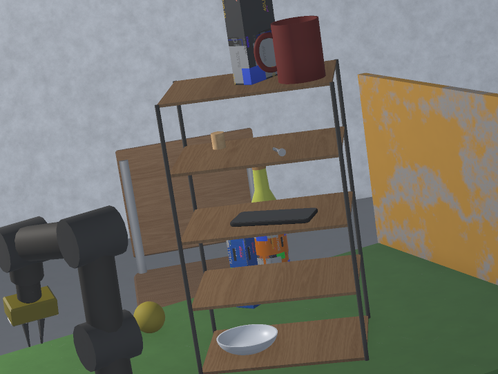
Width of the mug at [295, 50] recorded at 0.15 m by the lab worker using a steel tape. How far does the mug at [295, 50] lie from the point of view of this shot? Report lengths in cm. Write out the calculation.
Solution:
Physical span ~ 15.0 cm (your figure)
Opposite edges: (254, 55), (322, 47)
Span in pixels = sqrt((322 - 254)**2 + (55 - 47)**2) = 68 px
Focal length ~ 1400 px
Distance from the camera = focal length * physical span / span in pixels = 1400 * 15.0 / 68 = 308.8 cm
